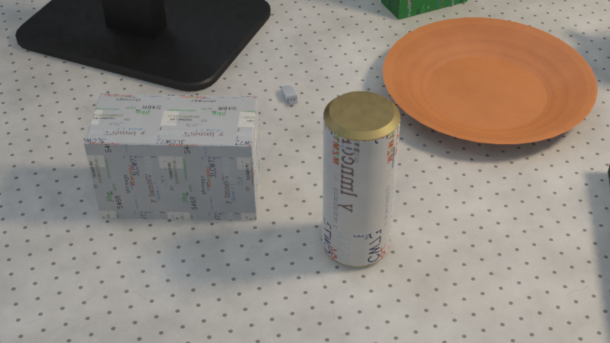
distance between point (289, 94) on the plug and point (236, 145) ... 6.9 inches.
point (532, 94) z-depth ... 33.1 inches.
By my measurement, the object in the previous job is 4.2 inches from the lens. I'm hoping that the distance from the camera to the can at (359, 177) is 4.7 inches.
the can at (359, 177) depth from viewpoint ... 24.4 inches.
